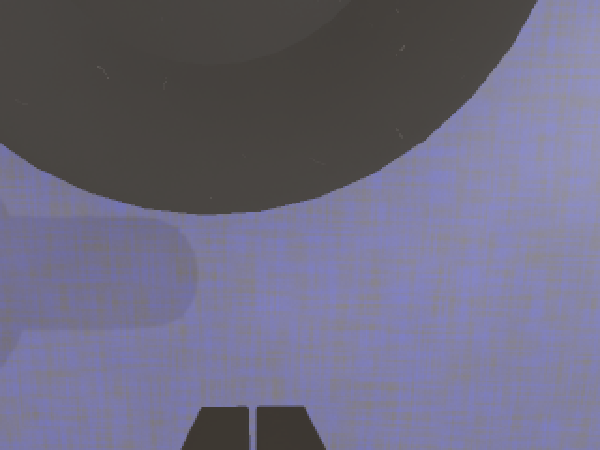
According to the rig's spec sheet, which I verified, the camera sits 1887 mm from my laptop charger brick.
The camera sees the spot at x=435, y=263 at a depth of 207 mm.
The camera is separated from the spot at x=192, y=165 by 185 mm.
